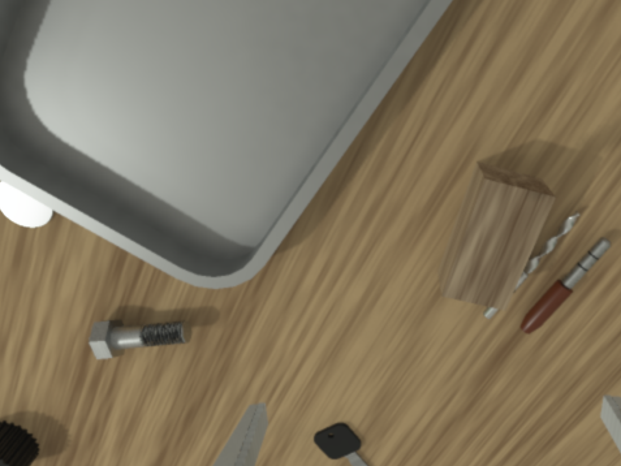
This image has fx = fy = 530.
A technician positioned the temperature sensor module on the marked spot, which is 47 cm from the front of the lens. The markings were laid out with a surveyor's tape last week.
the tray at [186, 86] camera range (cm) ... 23.5
